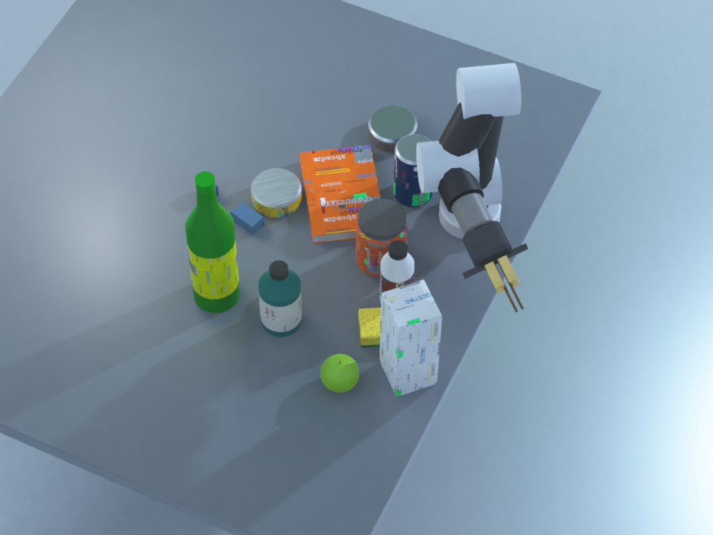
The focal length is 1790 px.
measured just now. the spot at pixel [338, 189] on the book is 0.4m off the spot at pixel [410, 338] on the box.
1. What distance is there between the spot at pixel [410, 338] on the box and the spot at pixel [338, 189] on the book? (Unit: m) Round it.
0.4m
